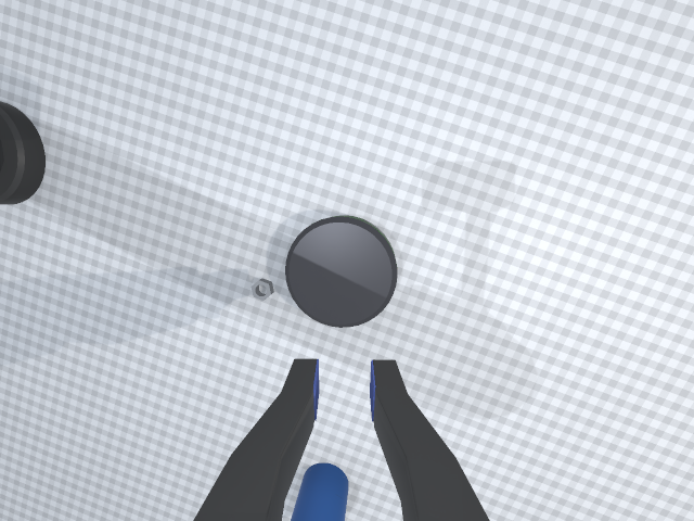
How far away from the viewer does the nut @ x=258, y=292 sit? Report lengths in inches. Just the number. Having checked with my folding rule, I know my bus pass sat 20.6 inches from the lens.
11.1
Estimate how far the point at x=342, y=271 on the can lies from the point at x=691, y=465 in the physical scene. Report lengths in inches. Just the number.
13.1
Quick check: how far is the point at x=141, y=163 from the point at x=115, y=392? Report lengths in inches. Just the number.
8.8
